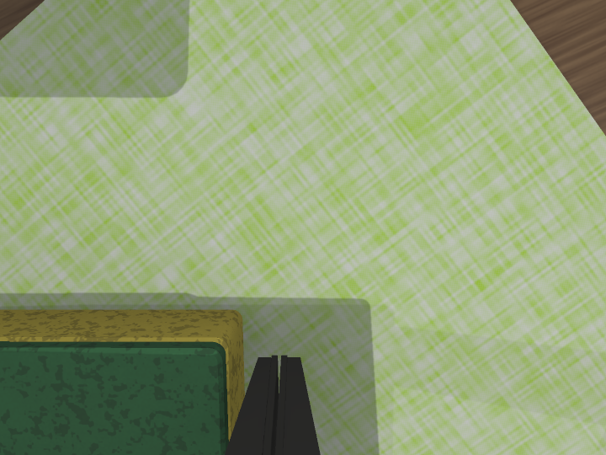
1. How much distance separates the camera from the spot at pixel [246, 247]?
about 5.7 inches
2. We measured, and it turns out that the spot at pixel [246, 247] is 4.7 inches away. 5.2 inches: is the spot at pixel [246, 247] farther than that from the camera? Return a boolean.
false
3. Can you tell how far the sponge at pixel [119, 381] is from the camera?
about 3.8 inches
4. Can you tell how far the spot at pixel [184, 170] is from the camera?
about 4.6 inches
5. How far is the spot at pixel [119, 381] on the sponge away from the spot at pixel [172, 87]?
about 2.6 inches
